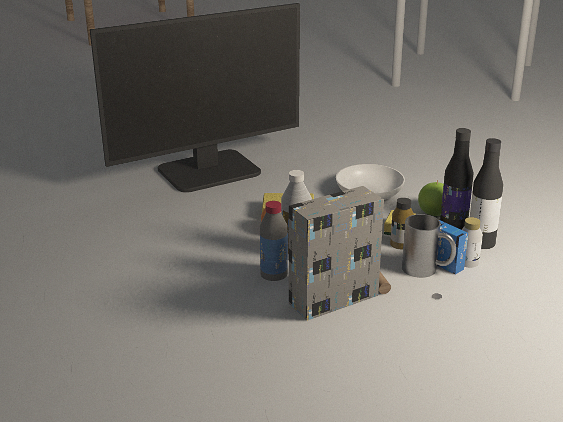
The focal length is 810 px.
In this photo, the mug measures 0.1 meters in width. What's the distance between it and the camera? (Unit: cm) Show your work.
Real size = 10.0 cm (given)
Endpoints: (403, 244), (455, 248)
Size in pixels = √((455 - 403)² + (248 - 244)²) = 52 px
Distance = focal length × real size / size in pixels = 810 × 10.0 / 52 = 155.8 cm
